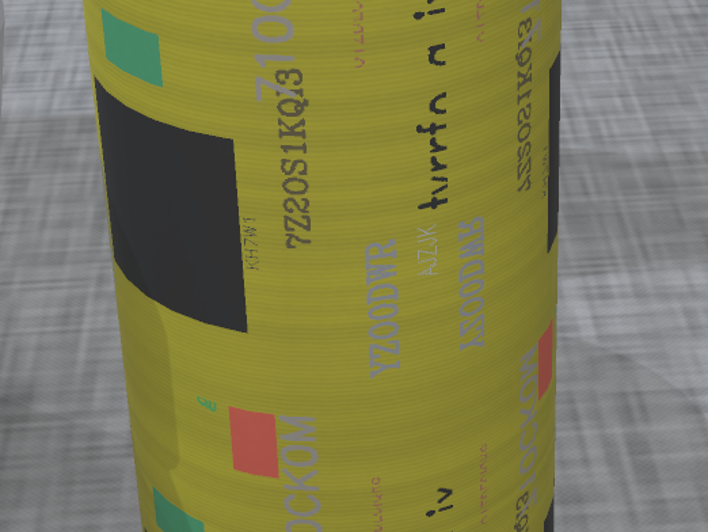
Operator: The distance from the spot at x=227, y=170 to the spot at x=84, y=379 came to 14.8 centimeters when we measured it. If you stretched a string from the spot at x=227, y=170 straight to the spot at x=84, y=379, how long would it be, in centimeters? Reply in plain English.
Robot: A string stretched from the spot at x=227, y=170 to the spot at x=84, y=379 would measure 14.8 cm.
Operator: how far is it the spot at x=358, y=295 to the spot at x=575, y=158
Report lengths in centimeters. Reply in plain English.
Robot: The spot at x=358, y=295 and the spot at x=575, y=158 are 20.6 cm apart.
